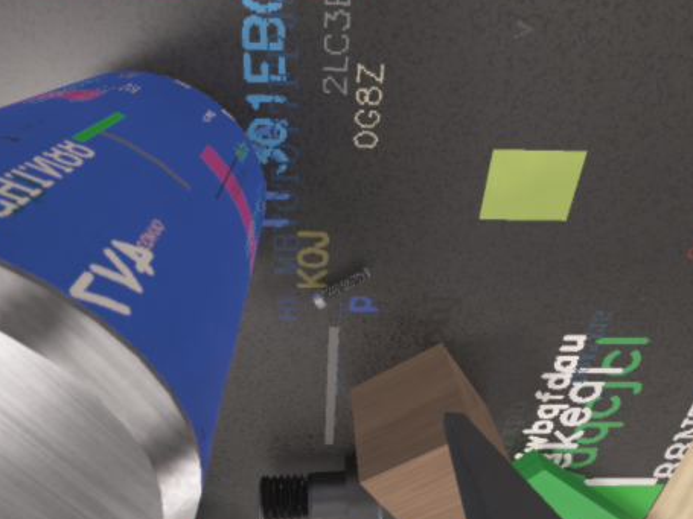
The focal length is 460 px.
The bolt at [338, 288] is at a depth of 17cm.
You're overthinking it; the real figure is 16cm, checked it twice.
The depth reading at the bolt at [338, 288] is 16cm.
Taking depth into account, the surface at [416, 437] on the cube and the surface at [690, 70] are 14cm apart.
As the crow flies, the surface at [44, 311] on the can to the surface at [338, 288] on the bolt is 12cm.
